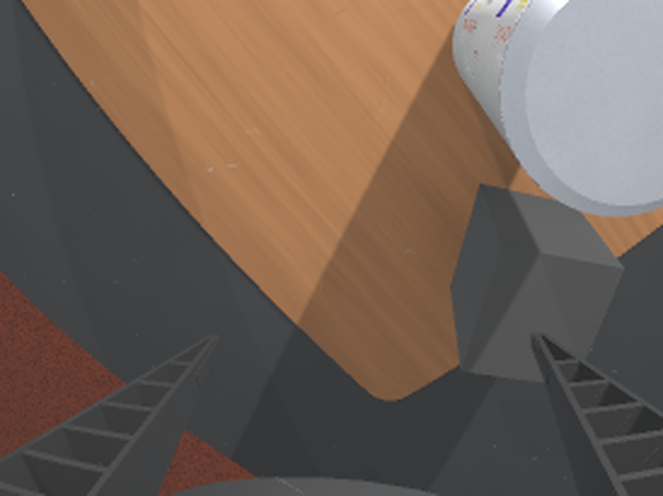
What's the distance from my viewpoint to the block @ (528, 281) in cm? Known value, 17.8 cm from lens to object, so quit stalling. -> The answer is 17.8 cm.
